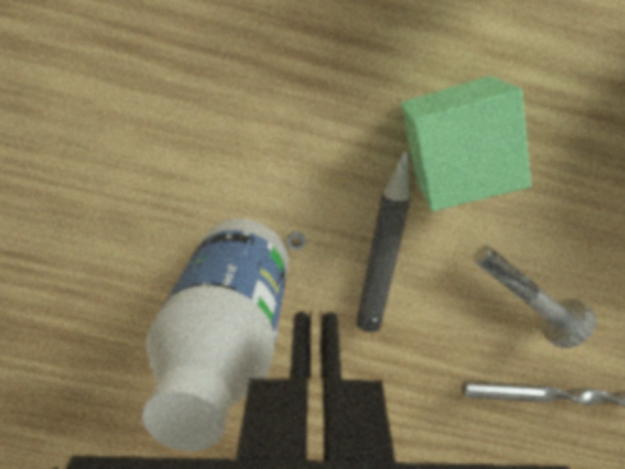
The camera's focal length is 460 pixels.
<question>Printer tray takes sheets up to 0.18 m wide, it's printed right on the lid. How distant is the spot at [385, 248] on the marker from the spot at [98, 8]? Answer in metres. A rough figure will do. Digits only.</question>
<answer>0.18</answer>
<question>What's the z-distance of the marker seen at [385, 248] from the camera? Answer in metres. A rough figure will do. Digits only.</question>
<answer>0.25</answer>
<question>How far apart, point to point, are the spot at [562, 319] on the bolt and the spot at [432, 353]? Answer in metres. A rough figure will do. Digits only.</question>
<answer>0.08</answer>
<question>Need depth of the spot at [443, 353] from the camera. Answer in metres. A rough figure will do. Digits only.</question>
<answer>0.3</answer>
